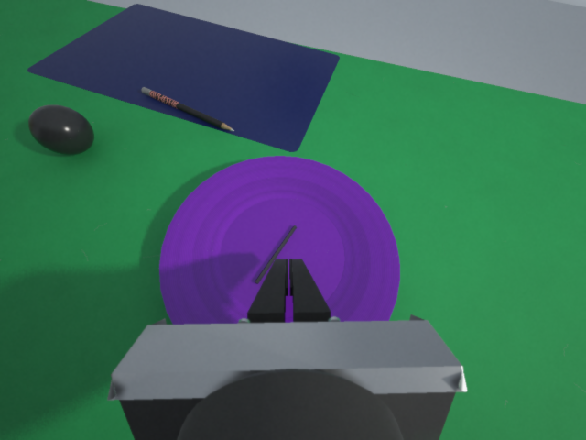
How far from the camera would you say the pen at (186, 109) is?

approximately 258 millimeters

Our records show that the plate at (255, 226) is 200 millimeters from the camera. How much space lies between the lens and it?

200 millimeters

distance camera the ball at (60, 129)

approximately 197 millimeters

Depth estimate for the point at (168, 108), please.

approximately 268 millimeters

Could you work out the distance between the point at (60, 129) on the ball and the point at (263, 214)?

approximately 187 millimeters

